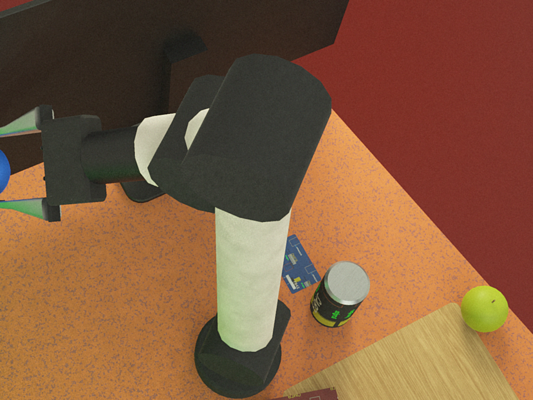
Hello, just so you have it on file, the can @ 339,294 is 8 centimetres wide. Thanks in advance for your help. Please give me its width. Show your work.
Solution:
True size ≈ 8.0 cm (your figure)
So the width is 8.0 cm.
